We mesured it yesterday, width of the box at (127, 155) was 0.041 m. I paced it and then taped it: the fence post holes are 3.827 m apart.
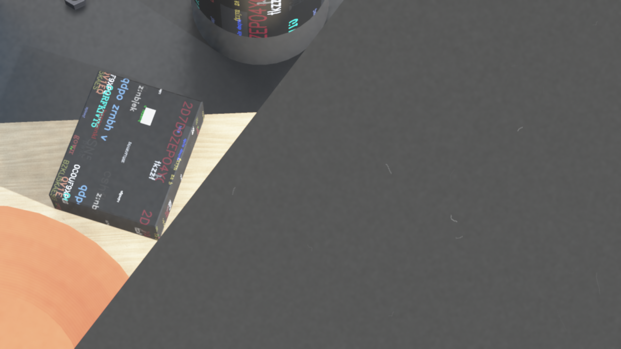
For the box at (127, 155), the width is 0.041 m.
